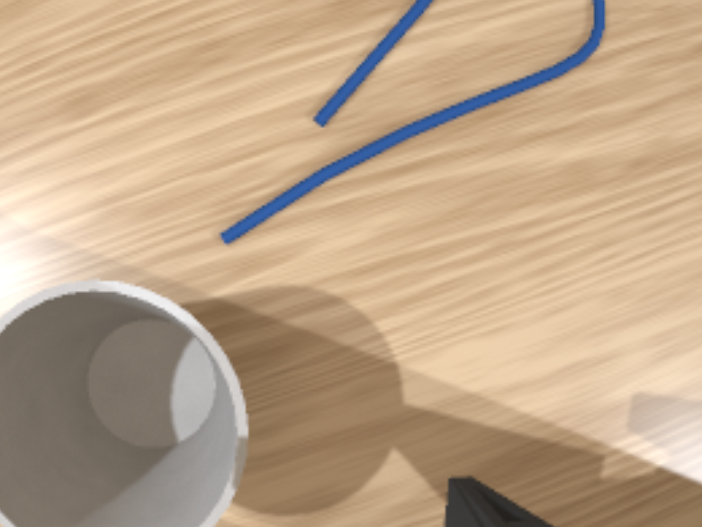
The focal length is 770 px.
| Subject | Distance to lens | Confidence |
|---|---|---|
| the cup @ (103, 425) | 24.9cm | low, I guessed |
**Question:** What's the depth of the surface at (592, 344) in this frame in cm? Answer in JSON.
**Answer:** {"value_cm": 32.7}

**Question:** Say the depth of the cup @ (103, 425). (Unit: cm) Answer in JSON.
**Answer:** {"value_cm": 29.9}

